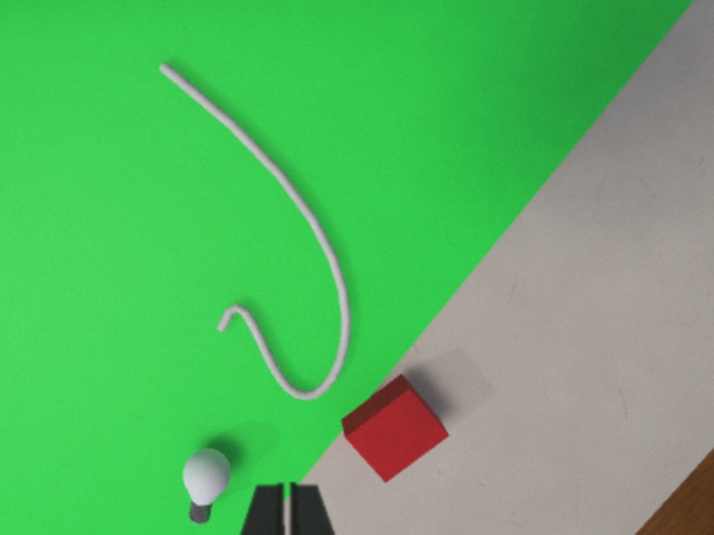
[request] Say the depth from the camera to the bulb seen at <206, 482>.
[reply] Approx. 33.7 centimetres
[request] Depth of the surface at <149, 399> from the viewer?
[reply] Approx. 35 centimetres
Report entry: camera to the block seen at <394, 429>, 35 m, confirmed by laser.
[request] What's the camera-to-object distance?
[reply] I think there's been a mix-up: it looks like 35.3 centimetres, not 35 m.
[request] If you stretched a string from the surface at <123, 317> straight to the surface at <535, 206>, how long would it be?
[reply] Approx. 26.4 centimetres
